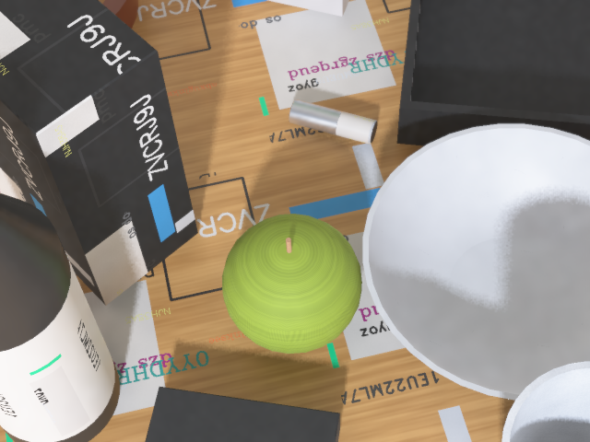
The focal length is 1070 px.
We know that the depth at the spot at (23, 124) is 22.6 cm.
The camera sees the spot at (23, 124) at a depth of 22.6 cm.
